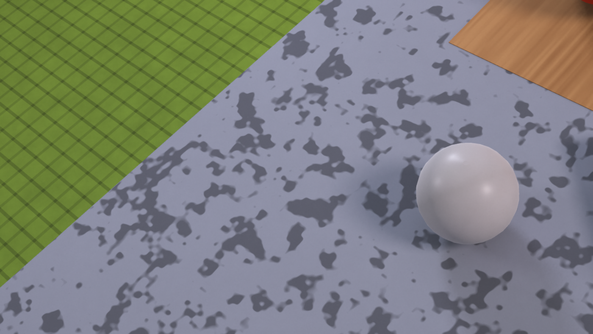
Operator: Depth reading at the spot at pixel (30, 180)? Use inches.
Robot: 65.5
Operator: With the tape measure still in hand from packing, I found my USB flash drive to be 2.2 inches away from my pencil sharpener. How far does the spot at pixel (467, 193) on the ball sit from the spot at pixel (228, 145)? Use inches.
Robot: 5
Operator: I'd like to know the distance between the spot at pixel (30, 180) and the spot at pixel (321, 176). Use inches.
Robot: 53.7
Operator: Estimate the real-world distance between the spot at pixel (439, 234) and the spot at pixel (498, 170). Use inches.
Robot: 1.4
